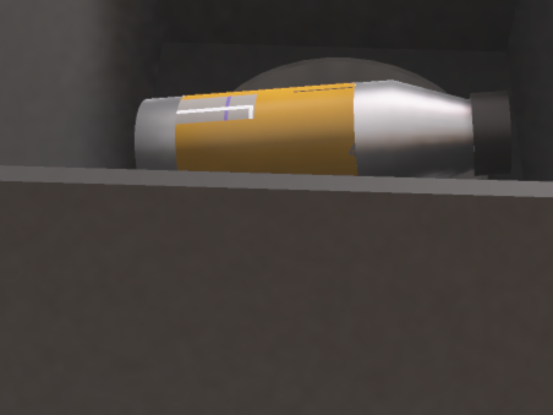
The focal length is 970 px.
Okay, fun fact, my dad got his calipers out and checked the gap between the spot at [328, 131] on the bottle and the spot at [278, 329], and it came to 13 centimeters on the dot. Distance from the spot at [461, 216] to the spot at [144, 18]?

34.7 centimeters.

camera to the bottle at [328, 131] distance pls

35.5 centimeters.

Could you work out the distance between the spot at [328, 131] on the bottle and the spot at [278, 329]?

13 centimeters.

